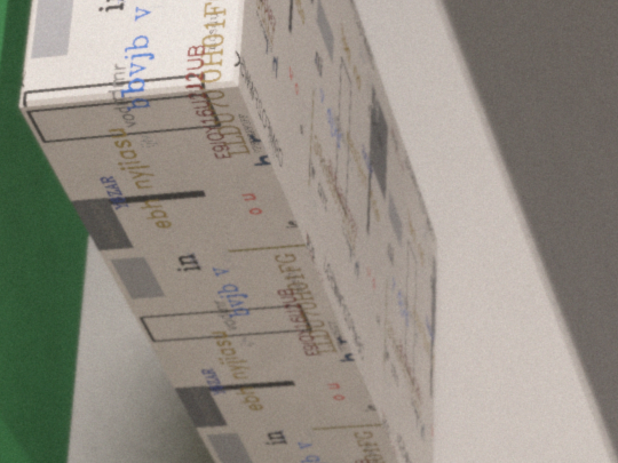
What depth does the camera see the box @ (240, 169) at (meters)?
I'd say 0.488 m.
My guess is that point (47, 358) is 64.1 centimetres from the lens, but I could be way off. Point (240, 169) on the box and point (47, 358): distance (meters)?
Approximately 0.17 m.
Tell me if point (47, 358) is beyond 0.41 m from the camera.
yes
